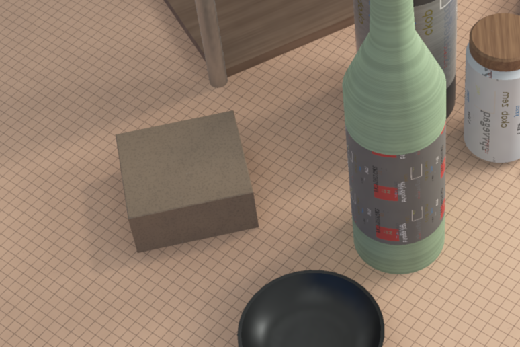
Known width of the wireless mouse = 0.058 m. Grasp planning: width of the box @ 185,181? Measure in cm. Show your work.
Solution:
Depth ≈ 109.0 cm
Edge pixels: (124, 194), (247, 168)
Size in the image = √((247 − 124)² + (194 − 168)²) = 126 px
Focal length ≈ 1300 px
Actual size = depth × size in the image ÷ focal length = 109.0 × 126 ÷ 1300 = 10.6 cm
